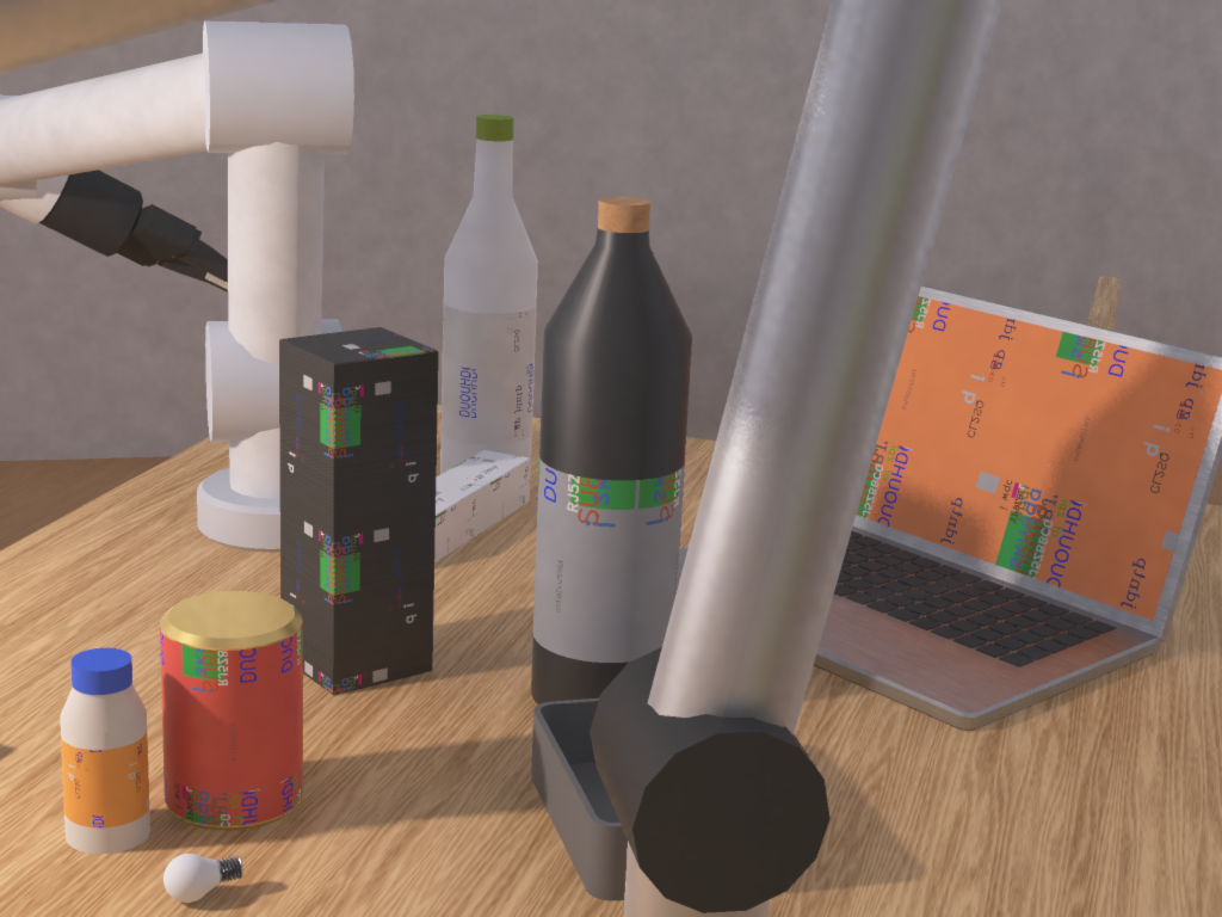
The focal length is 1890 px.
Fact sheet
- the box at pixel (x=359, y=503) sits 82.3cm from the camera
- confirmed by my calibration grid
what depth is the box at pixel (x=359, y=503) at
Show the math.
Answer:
Depth ~ 82.3 cm, as given
Answer: 82.3 cm
